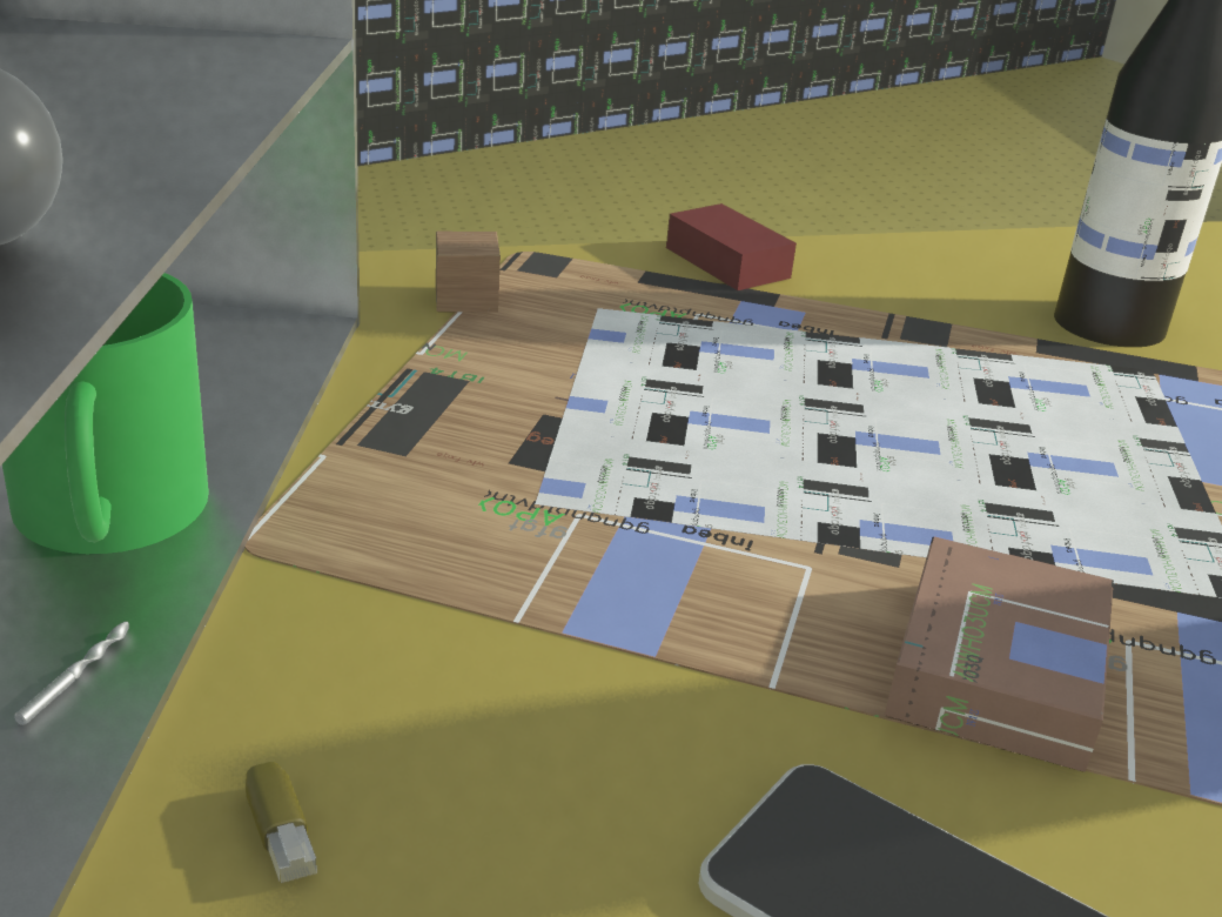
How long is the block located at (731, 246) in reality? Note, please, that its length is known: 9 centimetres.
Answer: 9 centimetres
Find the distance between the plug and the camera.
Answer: 47.8 centimetres
